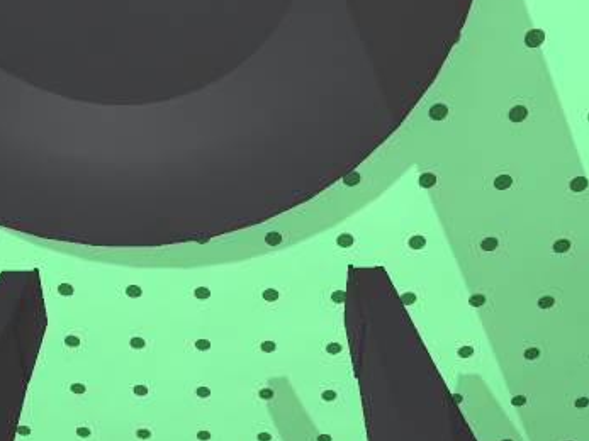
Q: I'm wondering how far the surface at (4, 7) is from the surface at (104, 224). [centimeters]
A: 8.8
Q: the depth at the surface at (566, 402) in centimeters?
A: 37.6
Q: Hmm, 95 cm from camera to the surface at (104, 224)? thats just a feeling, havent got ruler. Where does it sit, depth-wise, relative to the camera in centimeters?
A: 28.4
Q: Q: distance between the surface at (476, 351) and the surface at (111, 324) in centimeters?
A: 16.8
